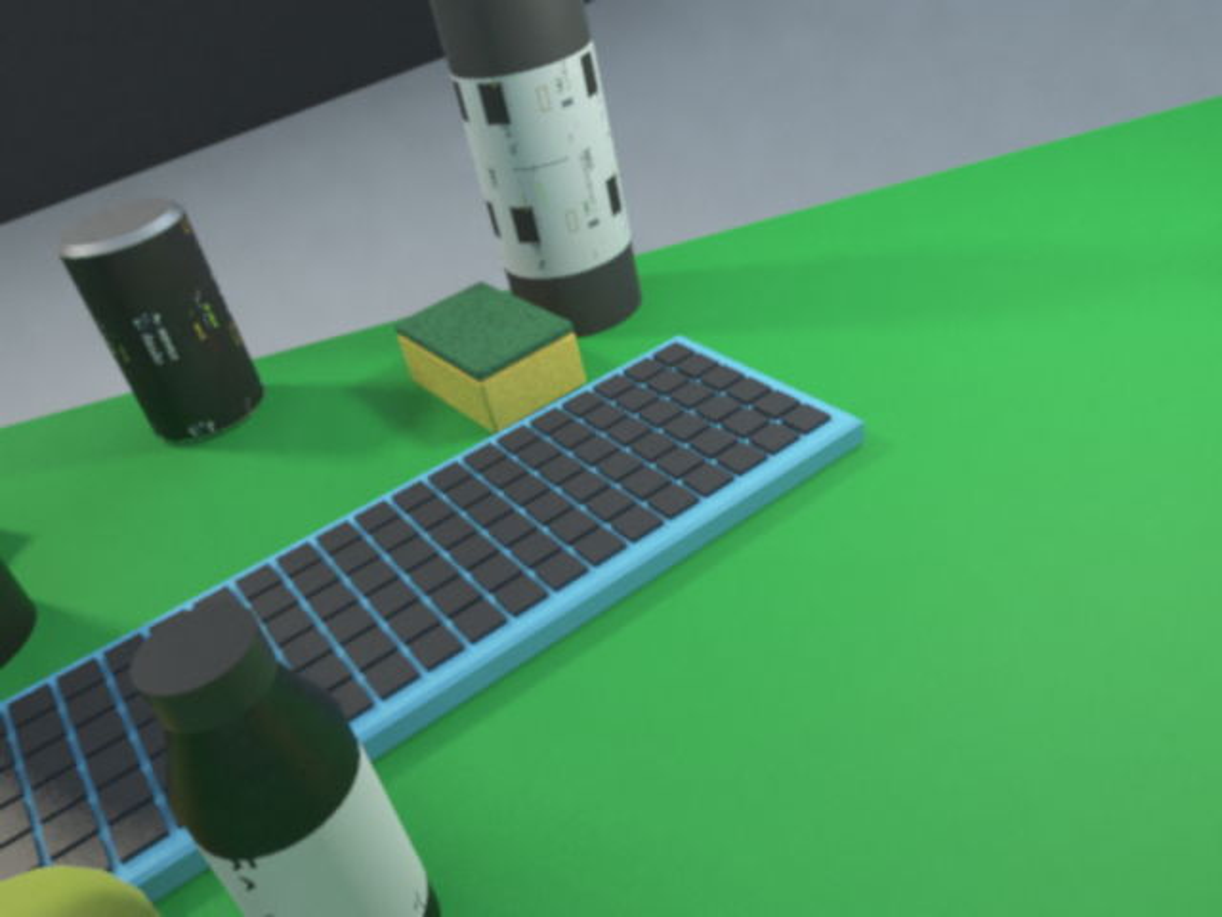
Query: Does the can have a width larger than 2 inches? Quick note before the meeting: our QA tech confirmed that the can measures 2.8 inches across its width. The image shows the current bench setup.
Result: yep
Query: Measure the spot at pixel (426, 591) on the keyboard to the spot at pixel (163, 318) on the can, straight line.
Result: approximately 10.6 inches
